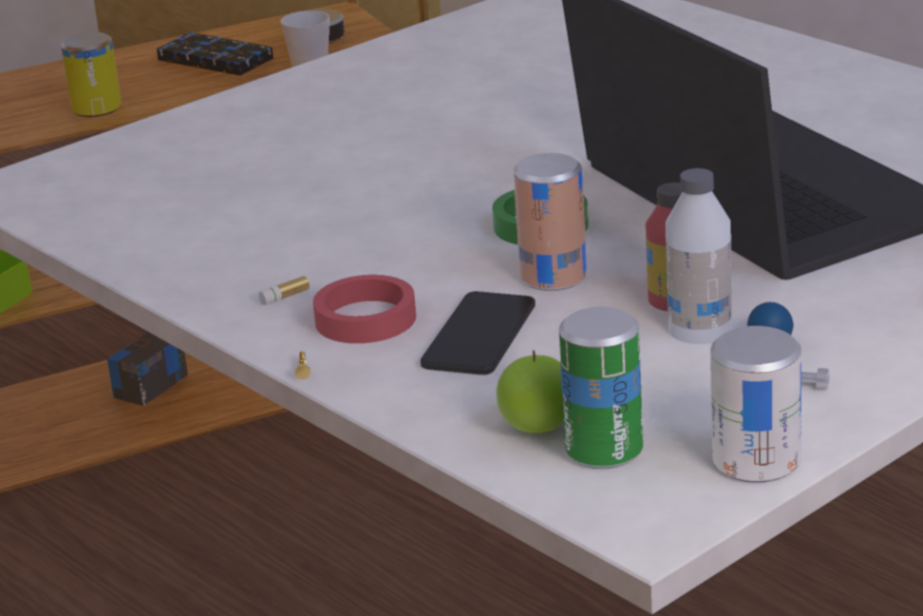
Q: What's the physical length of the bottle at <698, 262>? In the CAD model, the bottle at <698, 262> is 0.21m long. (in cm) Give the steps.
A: True size ≈ 21.0 cm, as given
Answer: 21.0 cm
